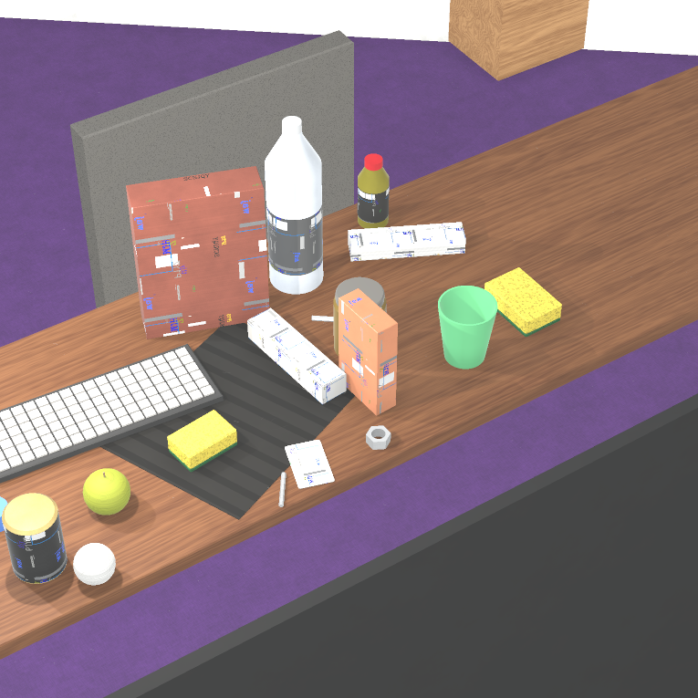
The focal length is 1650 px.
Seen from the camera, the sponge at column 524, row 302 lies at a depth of 2.6 m.
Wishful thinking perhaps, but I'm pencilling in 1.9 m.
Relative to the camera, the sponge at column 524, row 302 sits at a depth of 2.6 m.
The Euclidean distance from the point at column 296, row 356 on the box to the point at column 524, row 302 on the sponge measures 0.4 m.
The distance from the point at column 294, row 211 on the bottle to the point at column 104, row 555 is 0.6 m.
